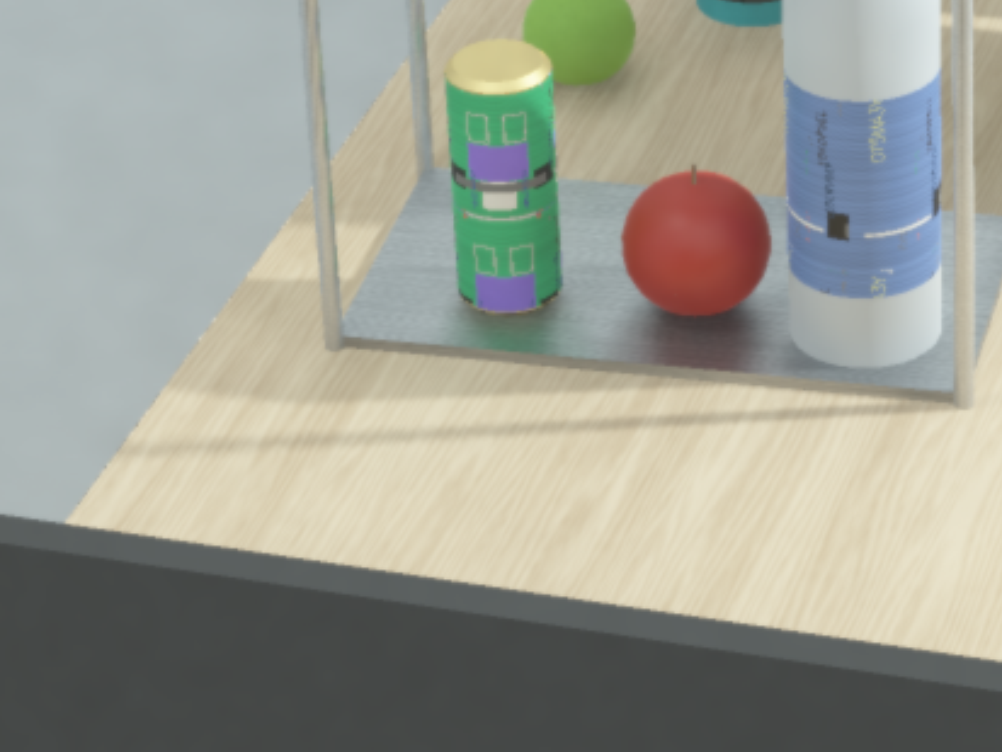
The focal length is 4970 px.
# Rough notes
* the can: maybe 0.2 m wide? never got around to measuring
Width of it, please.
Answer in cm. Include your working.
Distance ≈ 247.0 cm
Edges: (452, 179), (556, 174)
Span in pixels = √((556 - 452)² + (179 - 174)²) = 104 px
True span = distance × span in pixels / focal length = 247.0 × 104 / 4970 = 5.2 cm
